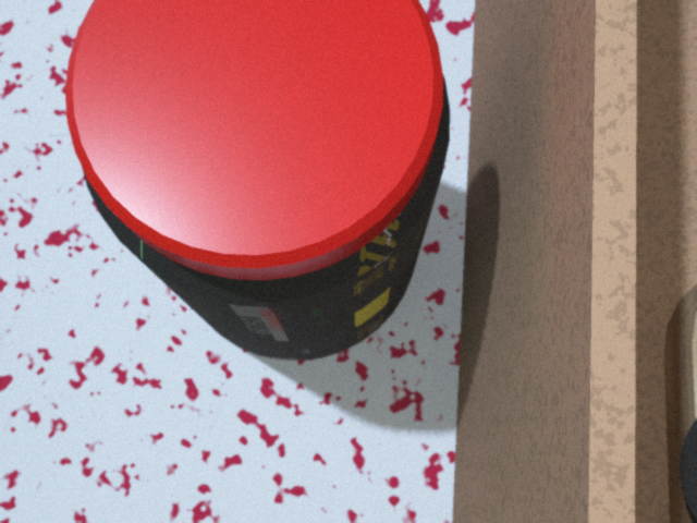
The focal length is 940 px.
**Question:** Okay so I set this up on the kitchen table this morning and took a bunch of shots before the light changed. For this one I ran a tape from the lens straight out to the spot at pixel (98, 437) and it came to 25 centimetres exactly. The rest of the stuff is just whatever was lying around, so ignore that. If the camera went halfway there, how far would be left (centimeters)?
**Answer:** 12.5 centimetres.

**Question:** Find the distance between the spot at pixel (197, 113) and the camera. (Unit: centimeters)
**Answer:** 14.7 centimetres.

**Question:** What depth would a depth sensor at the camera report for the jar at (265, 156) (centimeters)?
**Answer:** 14.6 centimetres.

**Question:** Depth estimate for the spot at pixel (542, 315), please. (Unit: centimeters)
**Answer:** 13.7 centimetres.

